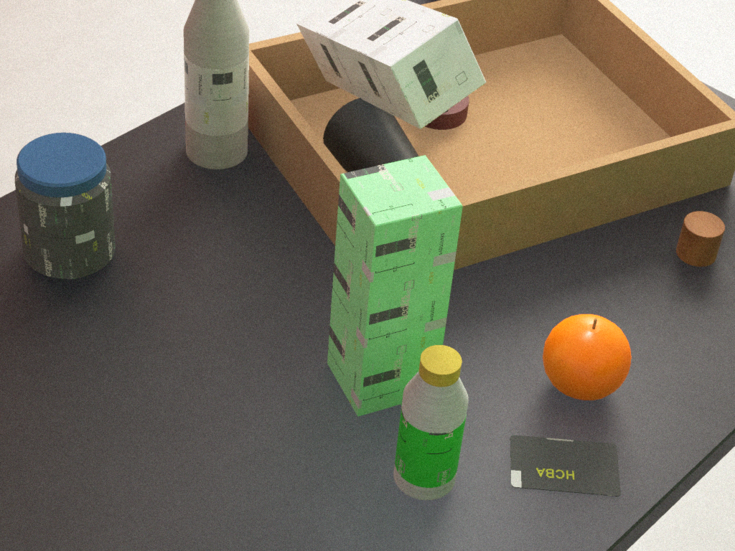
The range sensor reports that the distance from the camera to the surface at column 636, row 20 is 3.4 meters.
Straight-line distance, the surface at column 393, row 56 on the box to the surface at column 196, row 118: 0.257 meters.
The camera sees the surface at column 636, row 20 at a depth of 3.4 meters.
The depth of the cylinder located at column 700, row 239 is 1.562 meters.
